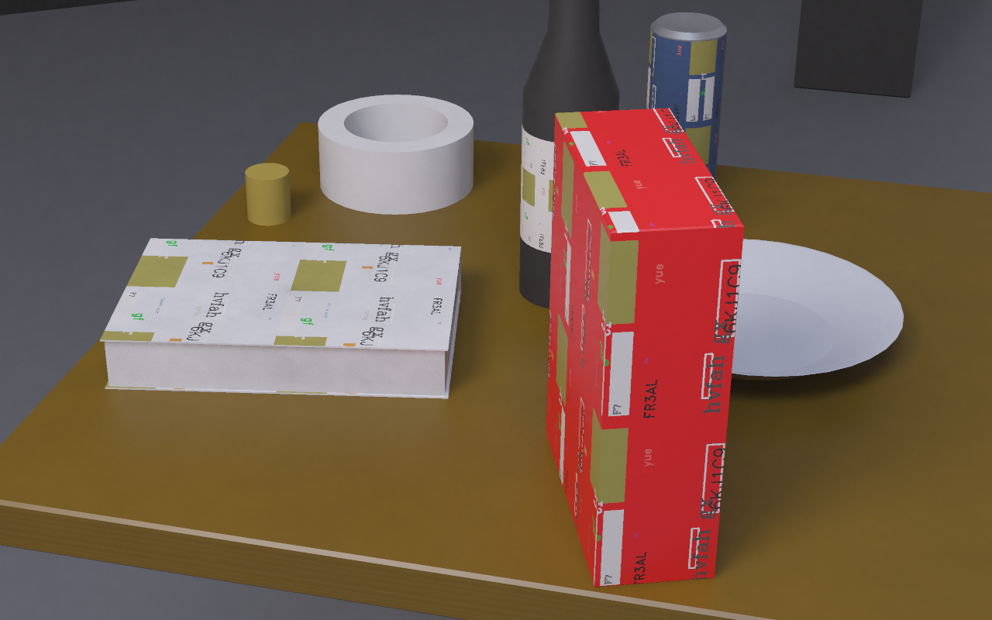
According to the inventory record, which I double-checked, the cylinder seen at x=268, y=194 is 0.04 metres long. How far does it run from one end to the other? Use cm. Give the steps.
True size ≈ 4.0 cm, as given
Answer: 4.0 cm
